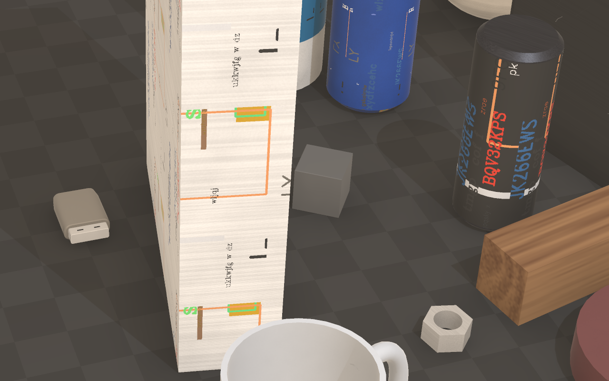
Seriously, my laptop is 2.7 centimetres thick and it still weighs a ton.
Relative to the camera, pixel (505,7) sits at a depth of 115.4 centimetres.
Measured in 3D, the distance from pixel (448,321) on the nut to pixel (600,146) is 19.1 centimetres.
